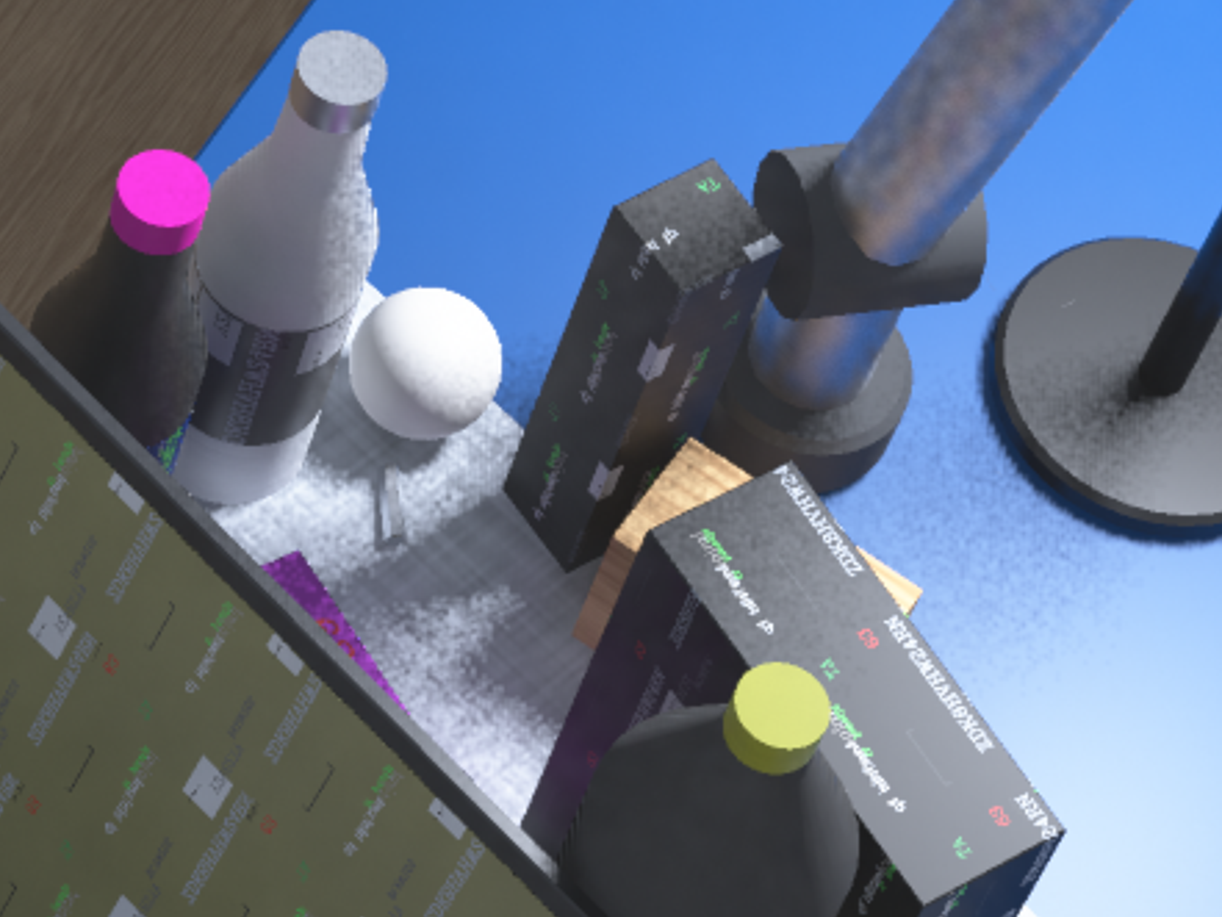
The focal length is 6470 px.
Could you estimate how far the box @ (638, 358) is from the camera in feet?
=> 7.3
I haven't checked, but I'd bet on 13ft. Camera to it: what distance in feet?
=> 7.3
